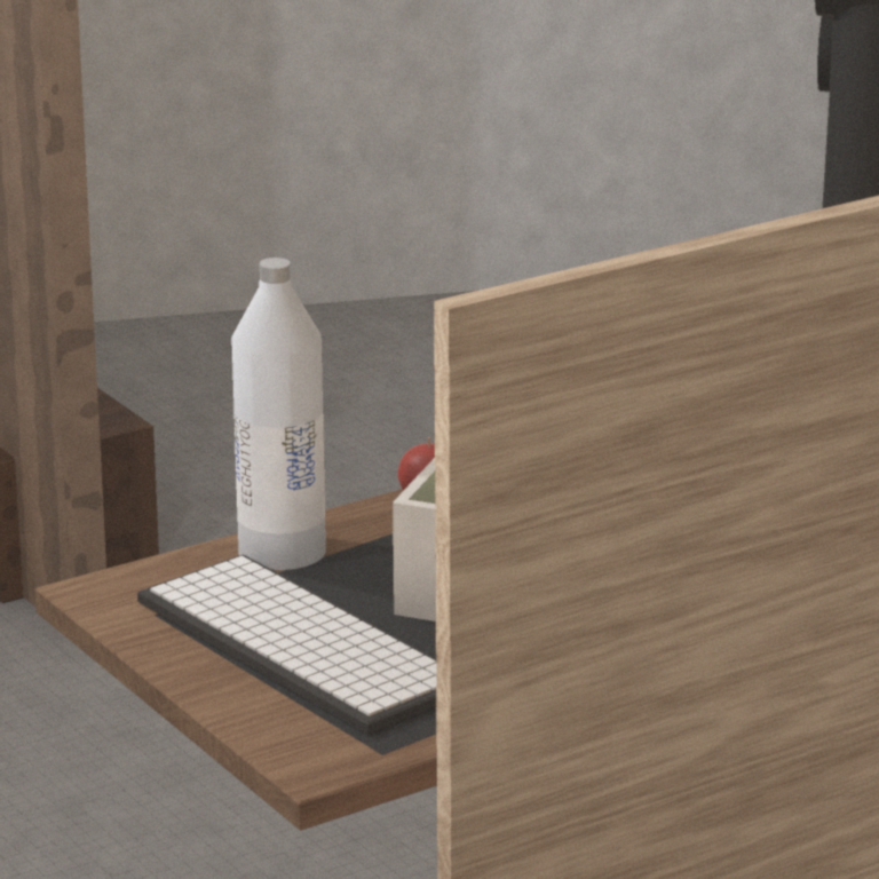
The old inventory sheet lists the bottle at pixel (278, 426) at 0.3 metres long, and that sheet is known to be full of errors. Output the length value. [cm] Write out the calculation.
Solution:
Distance ~ 328.9 cm
Opposite edges: (274, 257), (282, 569)
Apparent span = sqrt((282 - 274)**2 + (569 - 257)**2) = 312 px
Focal length ~ 3330 px
Actual span = distance * apparent span / focal length = 328.9 * 312 / 3330 = 30.8 cm
